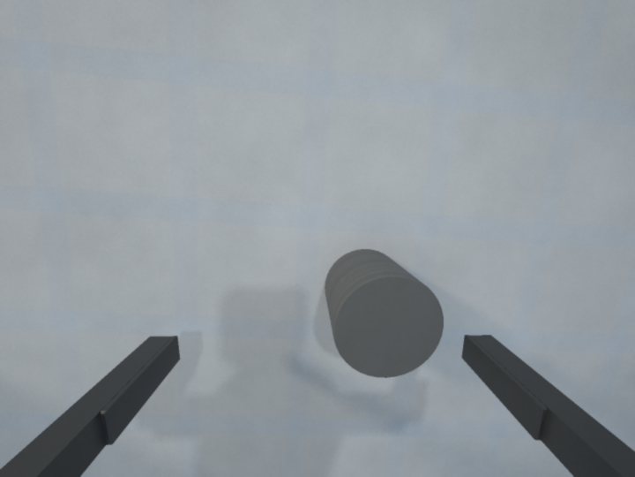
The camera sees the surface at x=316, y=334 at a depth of 132 mm.
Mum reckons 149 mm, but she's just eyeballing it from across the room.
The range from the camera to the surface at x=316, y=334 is 132 mm.
